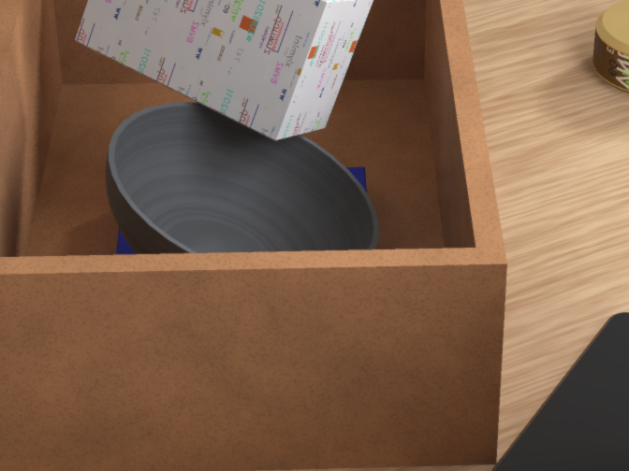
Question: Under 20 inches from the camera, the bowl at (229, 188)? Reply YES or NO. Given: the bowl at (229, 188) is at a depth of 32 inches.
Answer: NO

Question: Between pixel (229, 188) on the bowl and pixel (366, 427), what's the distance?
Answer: approximately 6 inches

